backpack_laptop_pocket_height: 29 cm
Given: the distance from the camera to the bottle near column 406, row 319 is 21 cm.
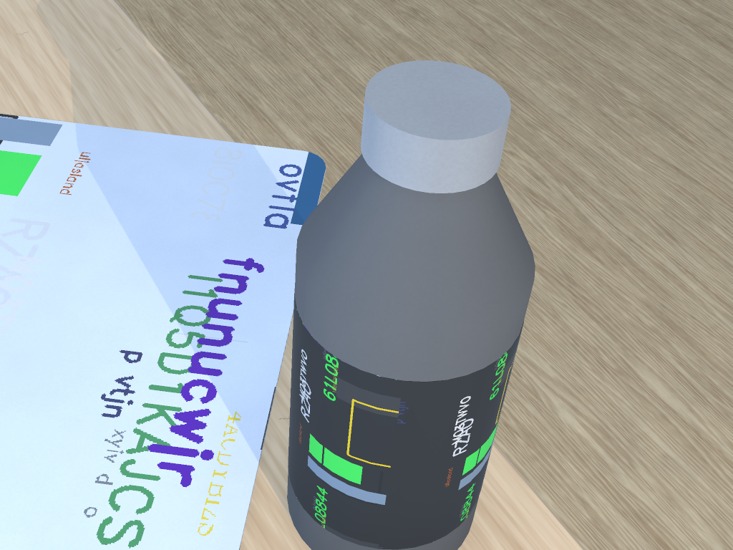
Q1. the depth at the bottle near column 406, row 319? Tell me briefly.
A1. The bottle near column 406, row 319 sits 21 cm from the camera.

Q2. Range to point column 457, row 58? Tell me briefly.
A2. In camera coordinates, point column 457, row 58 has a depth of 225 cm.

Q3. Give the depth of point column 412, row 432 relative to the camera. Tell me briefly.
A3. The distance from the camera to point column 412, row 432 is 23 cm.

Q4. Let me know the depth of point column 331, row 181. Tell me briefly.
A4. Point column 331, row 181 sits 188 cm from the camera.

